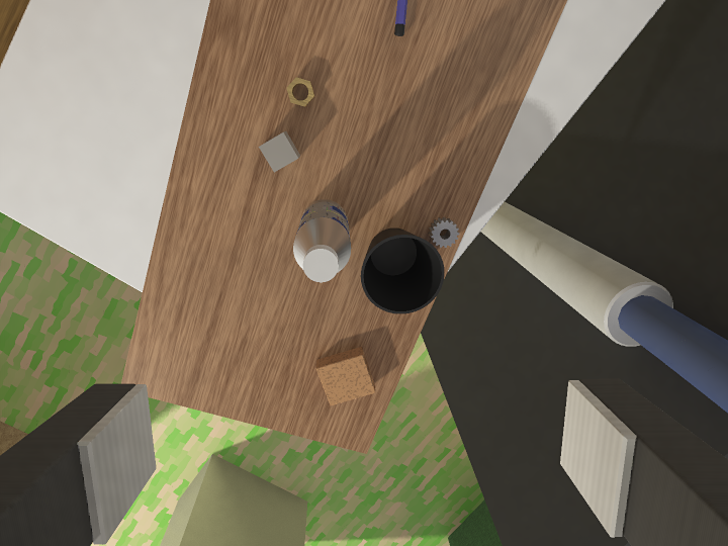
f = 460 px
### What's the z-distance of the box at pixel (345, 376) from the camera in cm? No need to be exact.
59 cm

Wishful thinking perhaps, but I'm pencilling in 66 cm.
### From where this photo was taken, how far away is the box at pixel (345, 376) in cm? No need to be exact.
59 cm

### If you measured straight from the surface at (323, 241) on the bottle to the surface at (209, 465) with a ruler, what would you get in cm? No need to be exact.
147 cm

